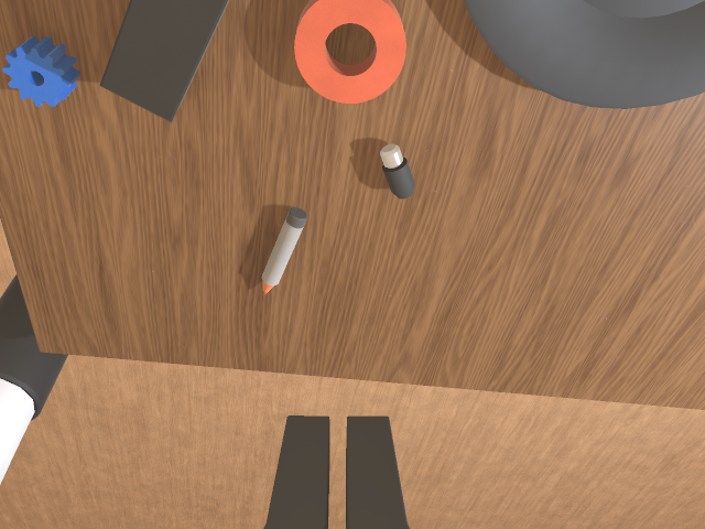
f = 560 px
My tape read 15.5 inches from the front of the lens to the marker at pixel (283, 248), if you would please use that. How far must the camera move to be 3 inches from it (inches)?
12.5
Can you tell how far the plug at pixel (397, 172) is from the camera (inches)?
13.9
